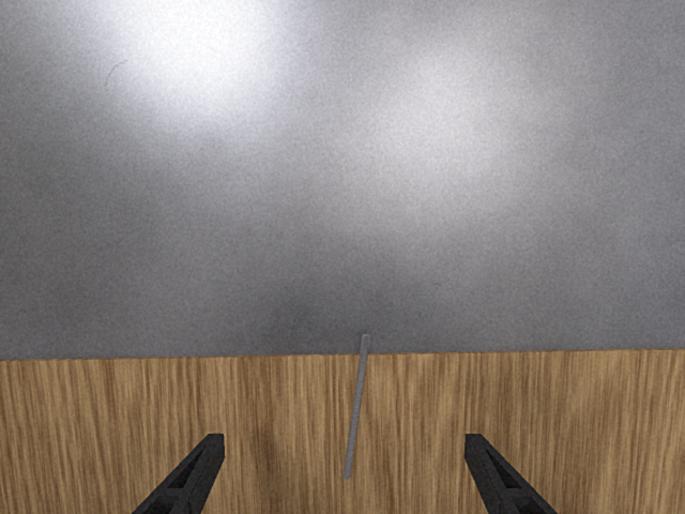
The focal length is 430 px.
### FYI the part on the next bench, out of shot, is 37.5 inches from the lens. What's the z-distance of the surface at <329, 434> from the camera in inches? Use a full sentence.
Measured from the camera, the surface at <329, 434> is 6.2 inches away.

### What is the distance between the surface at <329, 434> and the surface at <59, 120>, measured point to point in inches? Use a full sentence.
The 3D distance between the surface at <329, 434> and the surface at <59, 120> comes to 5.6 inches.

